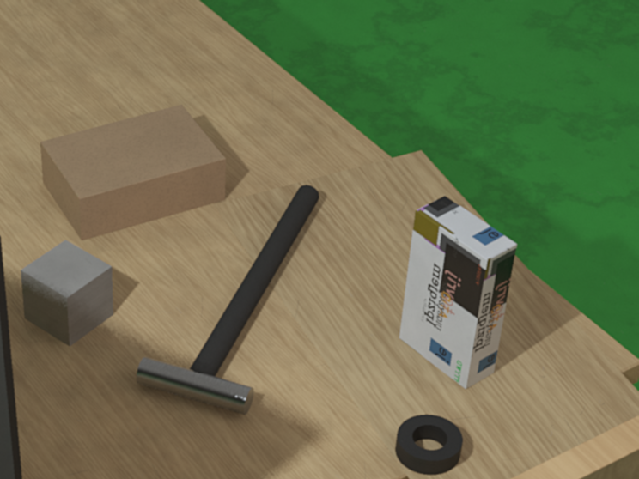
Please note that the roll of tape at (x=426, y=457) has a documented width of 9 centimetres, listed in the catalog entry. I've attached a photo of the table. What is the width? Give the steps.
True size = 9.0 cm (from the question)
No estimate is needed, so the answer is 9.0 cm.
